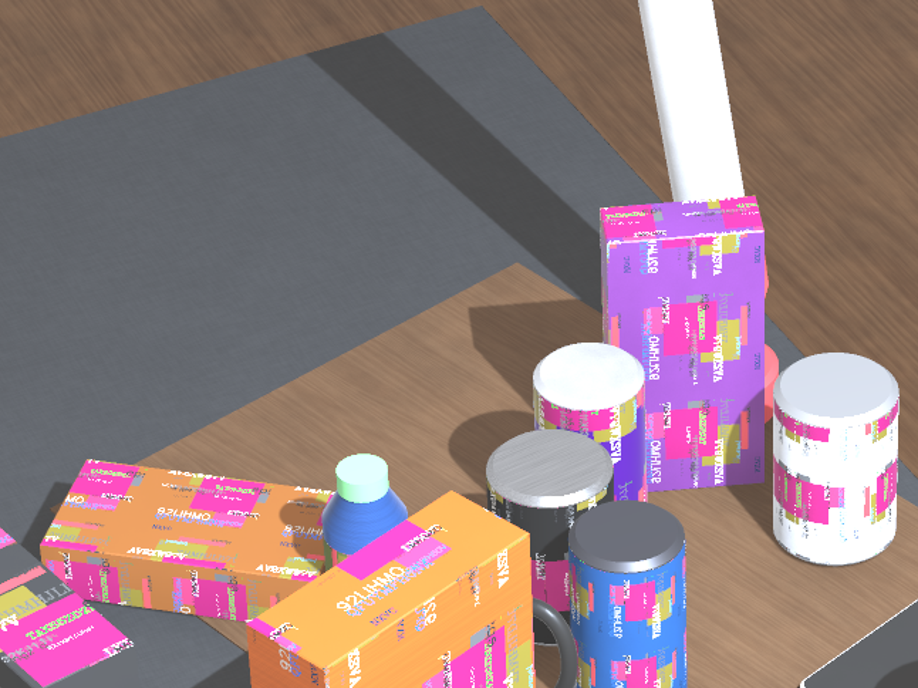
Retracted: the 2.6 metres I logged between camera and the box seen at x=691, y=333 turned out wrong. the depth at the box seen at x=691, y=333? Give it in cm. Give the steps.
True span ~ 9.0 cm
Edges: (614, 346), (763, 342)
Apparent span = sqrt((763 - 614)**2 + (346 - 342)**2) = 149 px
Focal length ~ 4750 px
Depth = focal length * true span / apparent span = 4750 * 9.0 / 149 = 286.9 cm
